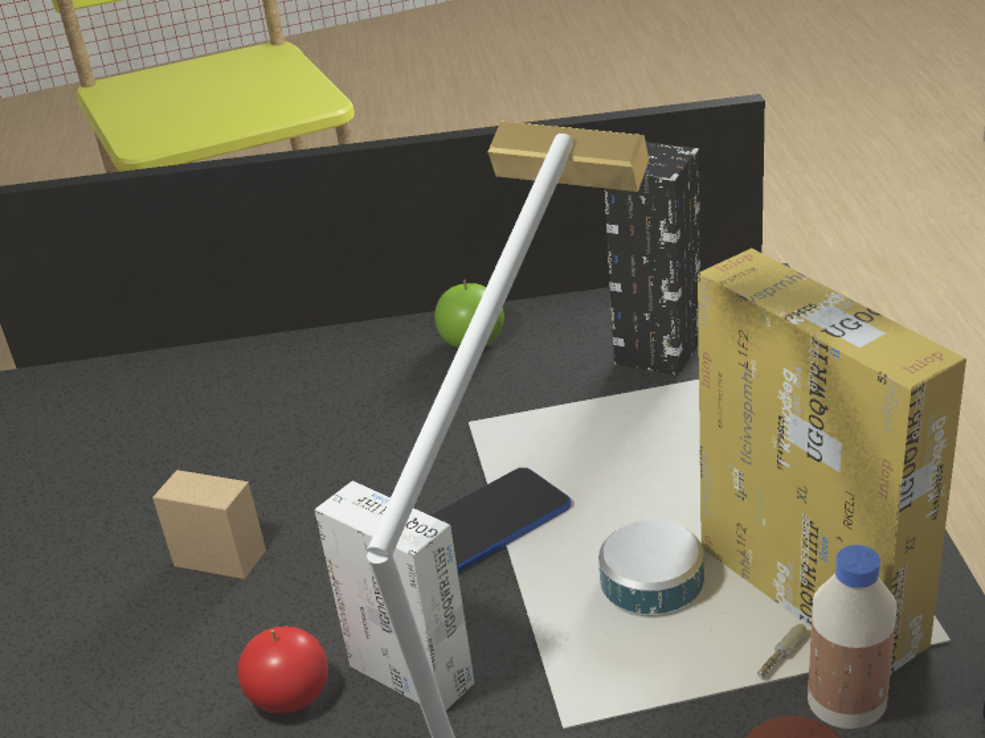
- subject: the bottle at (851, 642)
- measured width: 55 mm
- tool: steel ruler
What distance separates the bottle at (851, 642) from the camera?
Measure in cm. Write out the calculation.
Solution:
Physical size ≈ 5.5 cm (as stated)
Edges: (812, 634), (892, 639)
Apparent size = √((892 - 812)² + (639 - 634)²) = 80 px
Focal length ≈ 1420 px
Depth = focal length · physical size / apparent size = 1420 · 5.5 / 80 = 97.6 cm
